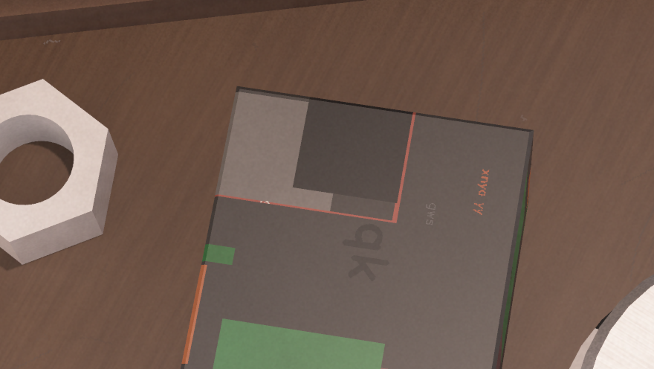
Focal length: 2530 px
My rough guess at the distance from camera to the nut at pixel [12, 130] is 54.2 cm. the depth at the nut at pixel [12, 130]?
It's 54.9 cm away.
